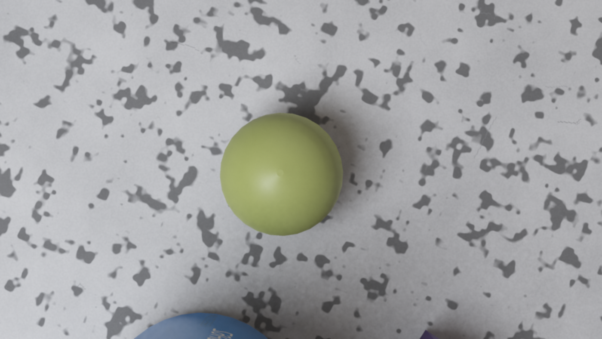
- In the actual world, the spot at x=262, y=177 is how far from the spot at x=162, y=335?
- About 5.8 centimeters apart.
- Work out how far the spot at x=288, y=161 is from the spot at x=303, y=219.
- That's roughly 2.1 centimeters.
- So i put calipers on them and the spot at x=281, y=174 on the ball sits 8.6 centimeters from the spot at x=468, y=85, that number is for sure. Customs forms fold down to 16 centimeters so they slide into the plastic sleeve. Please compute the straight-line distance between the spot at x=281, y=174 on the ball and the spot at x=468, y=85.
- Straight line: 8.6 centimeters.
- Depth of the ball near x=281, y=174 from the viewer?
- That's 29.4 centimeters.
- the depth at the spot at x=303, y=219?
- Depth: 30.2 centimeters.
